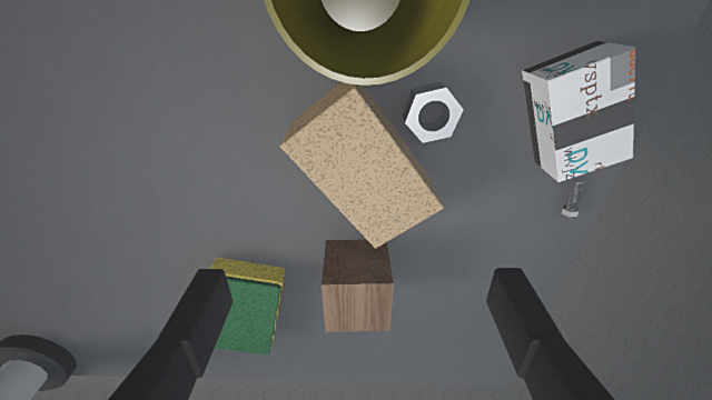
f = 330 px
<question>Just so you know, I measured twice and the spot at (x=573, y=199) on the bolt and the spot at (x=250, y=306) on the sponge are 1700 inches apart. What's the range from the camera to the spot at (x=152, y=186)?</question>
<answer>Around 11.9 inches.</answer>
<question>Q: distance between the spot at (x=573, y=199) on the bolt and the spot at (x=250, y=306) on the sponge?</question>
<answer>It looks closer to 13 inches, so I'd double-check that 1700 inches.</answer>
